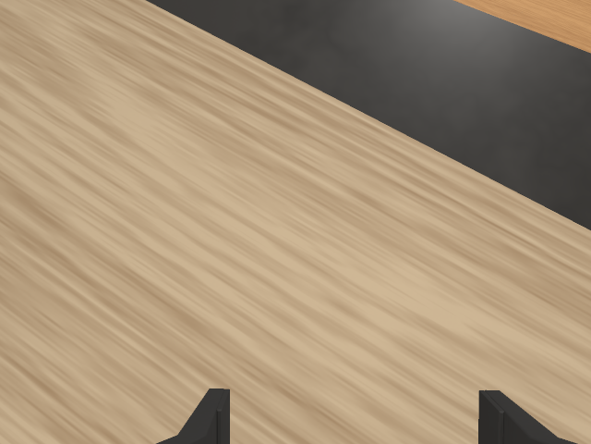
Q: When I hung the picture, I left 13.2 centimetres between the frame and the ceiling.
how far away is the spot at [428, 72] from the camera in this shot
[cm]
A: ~19.5 centimeters
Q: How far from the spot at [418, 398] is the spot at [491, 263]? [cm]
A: ~4.9 centimeters
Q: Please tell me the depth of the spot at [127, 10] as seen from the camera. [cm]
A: ~21.2 centimeters
